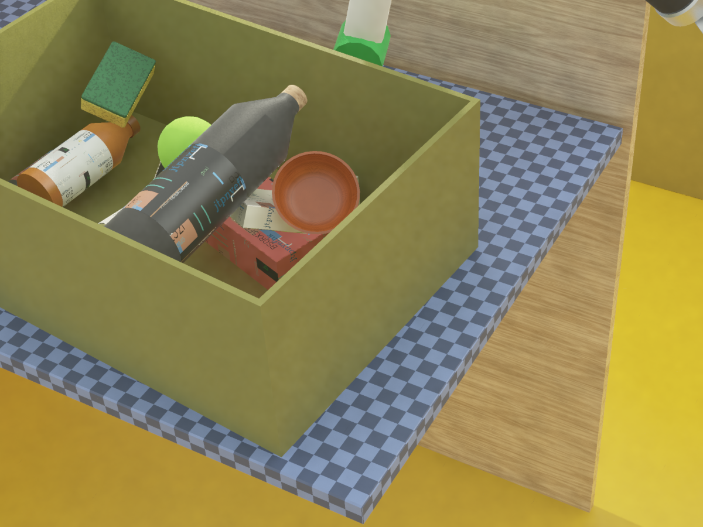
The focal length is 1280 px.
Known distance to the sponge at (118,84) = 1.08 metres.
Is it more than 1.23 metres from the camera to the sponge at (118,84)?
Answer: no
